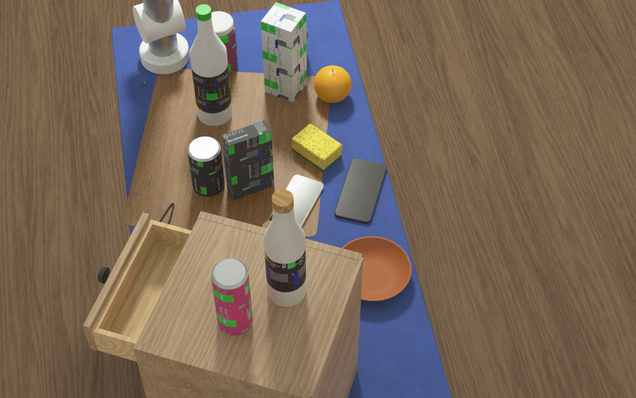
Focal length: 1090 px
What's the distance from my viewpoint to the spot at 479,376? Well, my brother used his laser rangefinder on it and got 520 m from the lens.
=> 520 m can't be right. It looks like about 2.86 m.
